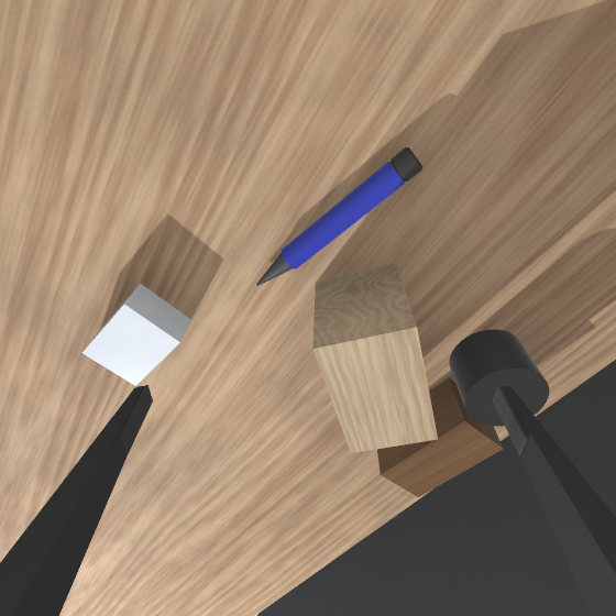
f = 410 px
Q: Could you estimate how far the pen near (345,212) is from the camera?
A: Approx. 0.163 meters.
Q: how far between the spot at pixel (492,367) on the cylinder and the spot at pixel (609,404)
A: Approx. 0.498 meters.
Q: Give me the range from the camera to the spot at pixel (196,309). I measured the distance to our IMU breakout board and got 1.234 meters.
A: Approx. 0.203 meters.
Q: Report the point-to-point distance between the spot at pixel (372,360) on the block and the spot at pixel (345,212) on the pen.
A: Approx. 0.059 meters.
